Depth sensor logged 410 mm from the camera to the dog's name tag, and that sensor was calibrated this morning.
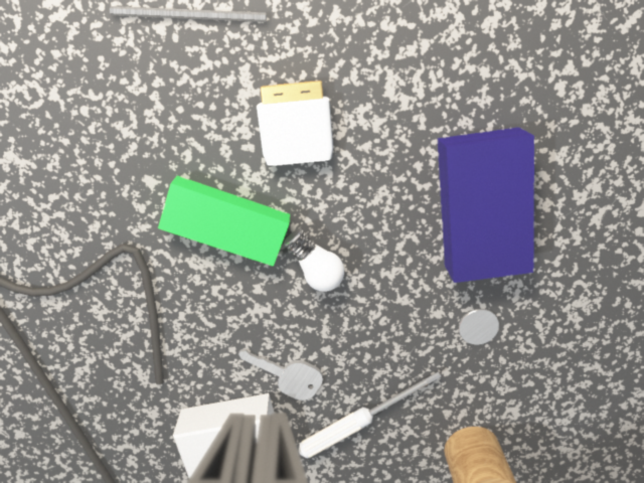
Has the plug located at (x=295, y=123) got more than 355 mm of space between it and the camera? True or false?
false

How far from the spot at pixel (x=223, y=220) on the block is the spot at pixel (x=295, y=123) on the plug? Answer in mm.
68 mm

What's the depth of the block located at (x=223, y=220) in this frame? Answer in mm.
324 mm

